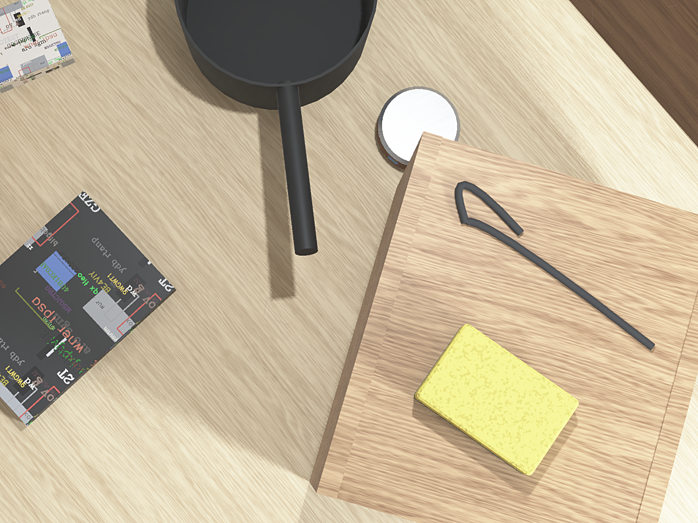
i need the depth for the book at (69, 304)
around 1.474m
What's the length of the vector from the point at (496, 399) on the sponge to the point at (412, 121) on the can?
around 0.407m
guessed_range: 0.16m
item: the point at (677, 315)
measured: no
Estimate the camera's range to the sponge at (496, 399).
around 1.184m
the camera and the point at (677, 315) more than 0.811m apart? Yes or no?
yes
